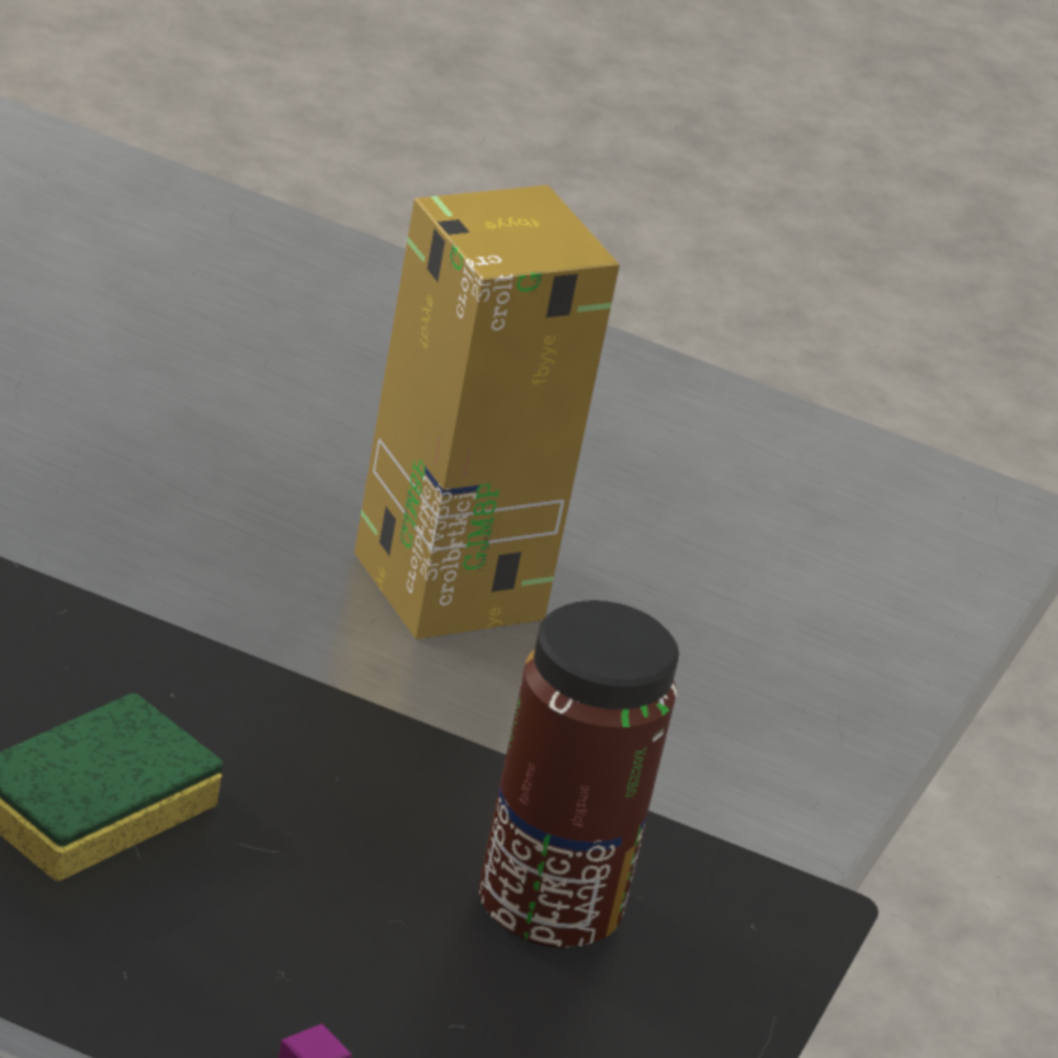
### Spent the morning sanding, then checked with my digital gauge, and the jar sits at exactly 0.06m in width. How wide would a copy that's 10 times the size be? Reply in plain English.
It works out to 0.6m.

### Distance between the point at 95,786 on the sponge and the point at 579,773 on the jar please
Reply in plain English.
A straight line from the point at 95,786 on the sponge to the point at 579,773 on the jar would be 0.21m long.

